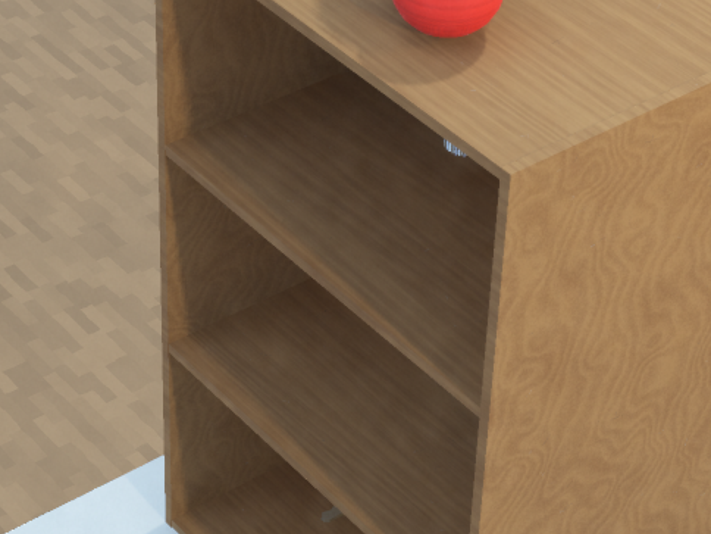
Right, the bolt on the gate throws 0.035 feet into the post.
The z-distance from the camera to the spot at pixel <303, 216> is 4.6 feet.
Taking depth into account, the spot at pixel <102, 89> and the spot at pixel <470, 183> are 6.1 feet apart.
